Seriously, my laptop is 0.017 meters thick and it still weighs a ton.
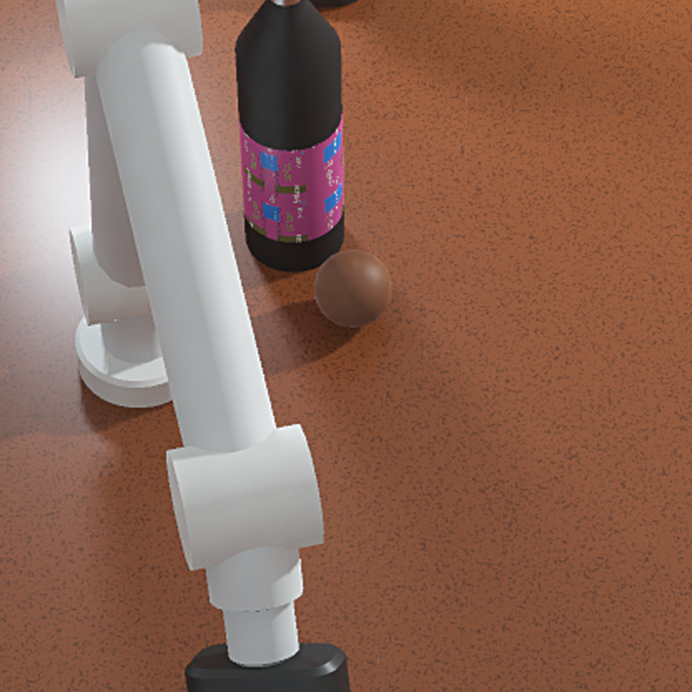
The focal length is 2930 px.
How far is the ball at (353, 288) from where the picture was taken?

2.47 meters

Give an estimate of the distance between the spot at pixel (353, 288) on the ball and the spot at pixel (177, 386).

0.53 meters

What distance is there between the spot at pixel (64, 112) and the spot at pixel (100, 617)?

0.56 meters

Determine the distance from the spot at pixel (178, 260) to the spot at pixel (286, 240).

0.57 meters

